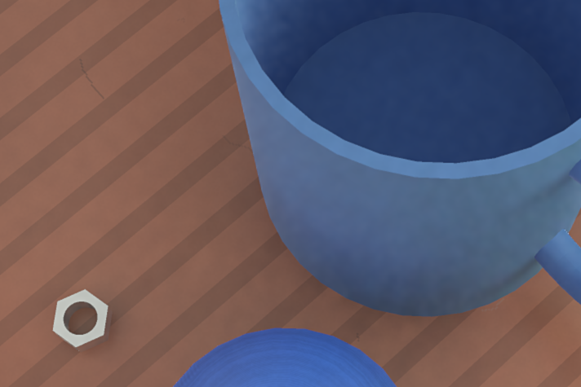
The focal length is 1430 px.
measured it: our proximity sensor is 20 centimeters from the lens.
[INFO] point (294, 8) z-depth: 34.7 centimeters
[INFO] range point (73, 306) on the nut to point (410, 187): 13 centimeters
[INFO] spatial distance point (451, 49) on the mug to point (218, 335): 9.8 centimeters
